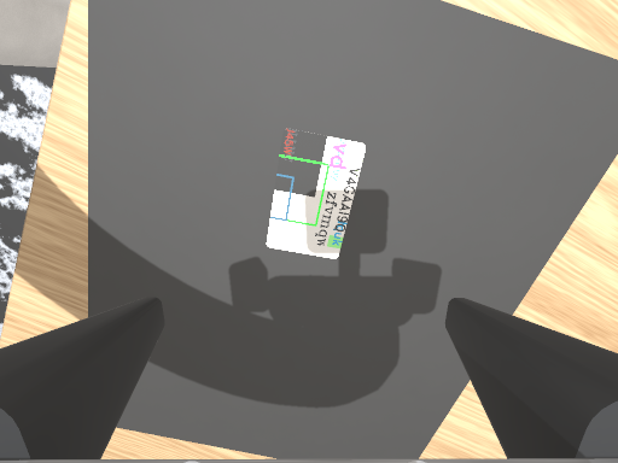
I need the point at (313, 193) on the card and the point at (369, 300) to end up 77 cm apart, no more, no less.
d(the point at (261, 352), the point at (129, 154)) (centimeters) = 19
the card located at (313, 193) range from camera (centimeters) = 23
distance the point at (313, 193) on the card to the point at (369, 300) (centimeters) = 10
